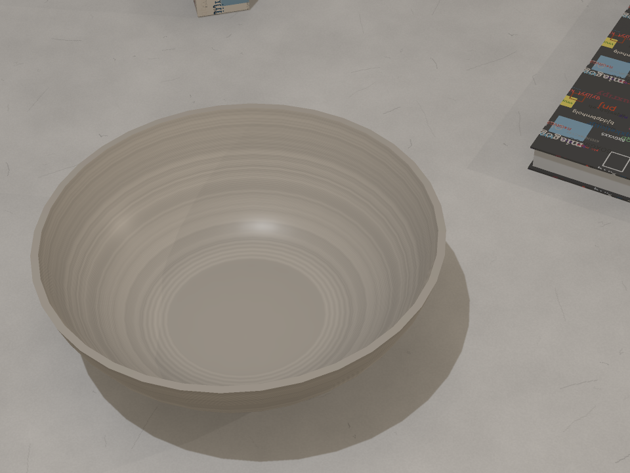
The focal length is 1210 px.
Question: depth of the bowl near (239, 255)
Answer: 524 mm.

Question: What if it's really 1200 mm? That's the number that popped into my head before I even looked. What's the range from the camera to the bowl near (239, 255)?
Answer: 524 mm.

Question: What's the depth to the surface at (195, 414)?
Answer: 468 mm.

